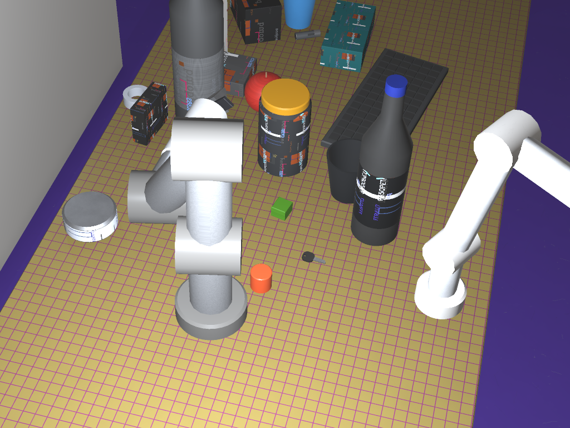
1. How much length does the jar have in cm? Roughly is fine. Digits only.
16
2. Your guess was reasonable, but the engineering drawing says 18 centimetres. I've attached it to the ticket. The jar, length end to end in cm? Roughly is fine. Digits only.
18
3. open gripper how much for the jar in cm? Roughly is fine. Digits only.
9
